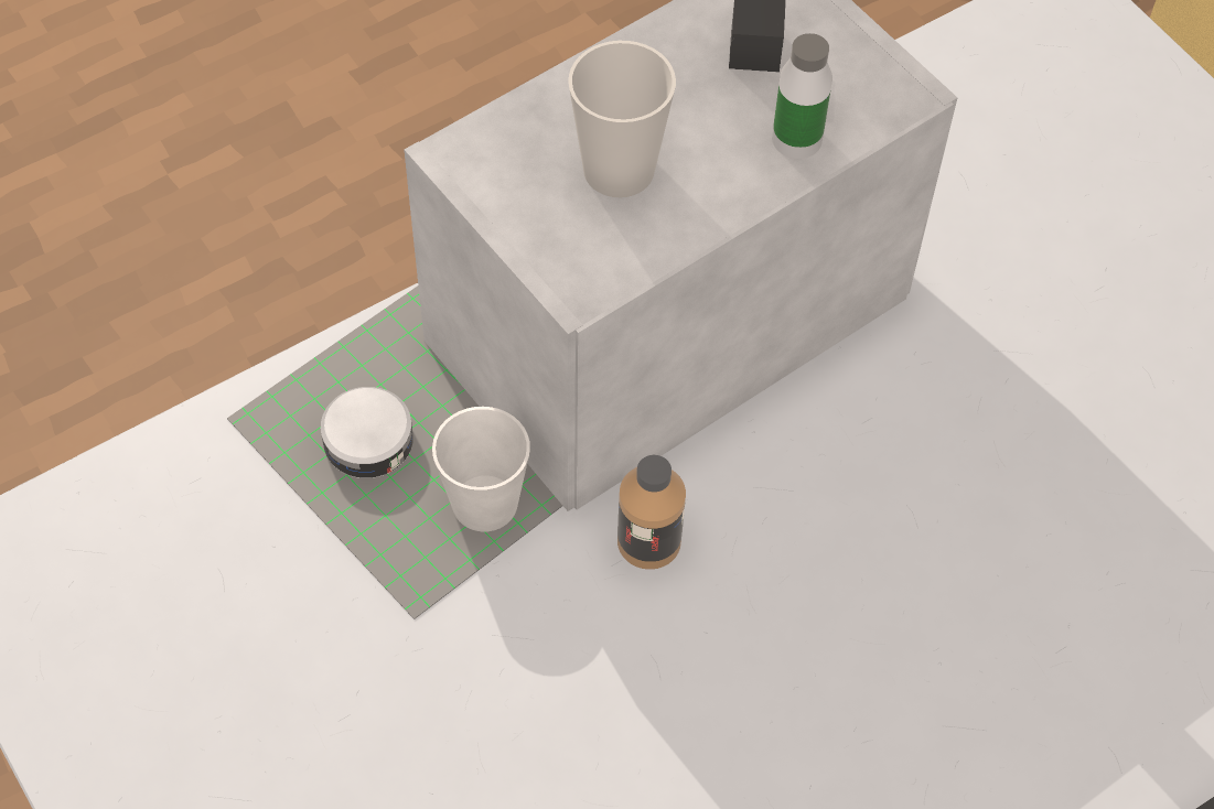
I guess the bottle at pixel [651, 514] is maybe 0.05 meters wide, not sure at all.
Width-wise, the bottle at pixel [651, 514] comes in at 0.06 meters.
